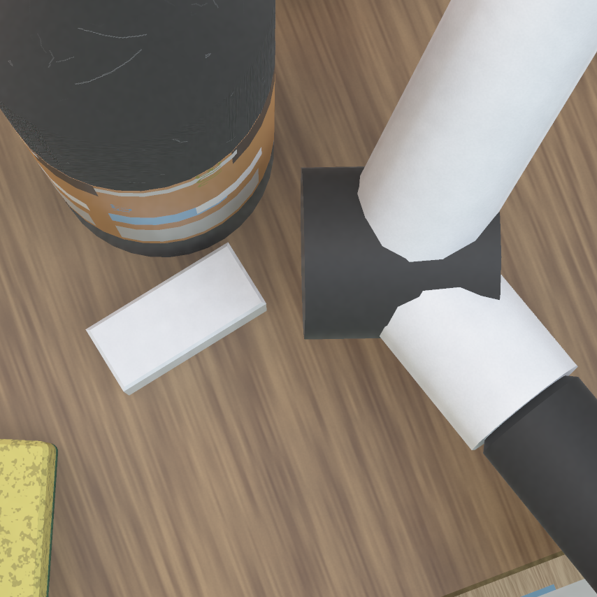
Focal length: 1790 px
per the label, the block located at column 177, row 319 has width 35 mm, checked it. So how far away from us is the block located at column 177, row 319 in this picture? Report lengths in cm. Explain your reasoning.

Physical span ≈ 3.5 cm (given)
Endpoints: (157, 286), (198, 352)
Span in pixels = √((198 - 157)² + (352 - 286)²) = 78 px
Distance = focal length × physical span / span in pixels = 1790 × 3.5 / 78 = 80.3 cm
